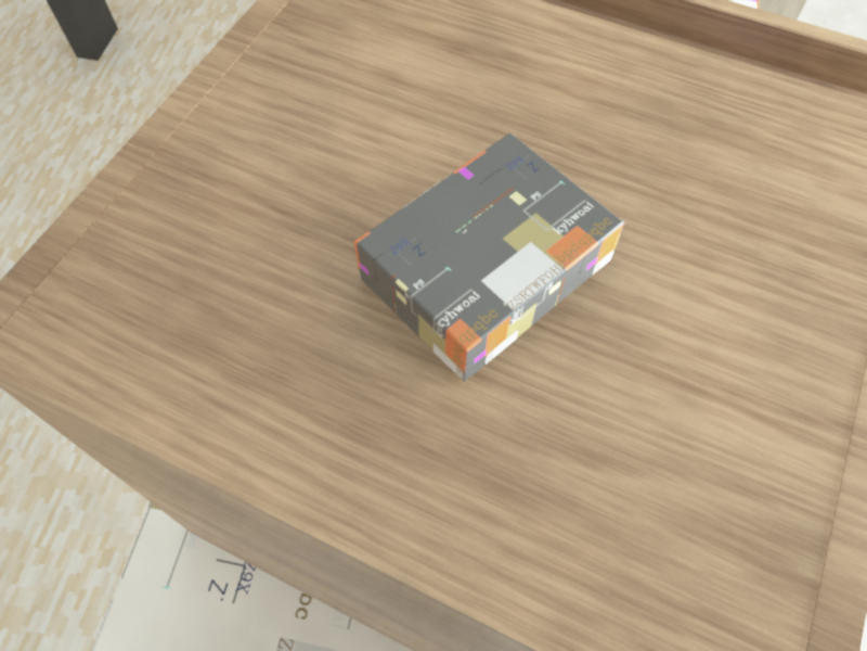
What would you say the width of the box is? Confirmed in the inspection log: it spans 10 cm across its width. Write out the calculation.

Physical size = 10.0 cm (given)
There's nothing to calculate: the width is 10.0 cm.
